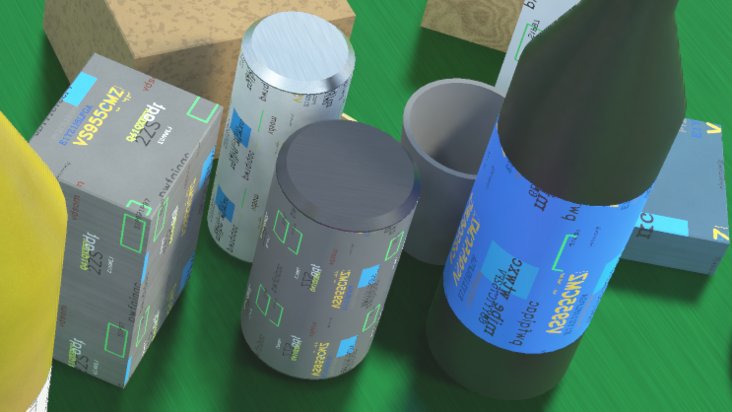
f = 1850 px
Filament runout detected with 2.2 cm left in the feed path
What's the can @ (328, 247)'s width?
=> 6.4 cm
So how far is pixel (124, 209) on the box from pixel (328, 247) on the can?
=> 9.4 cm
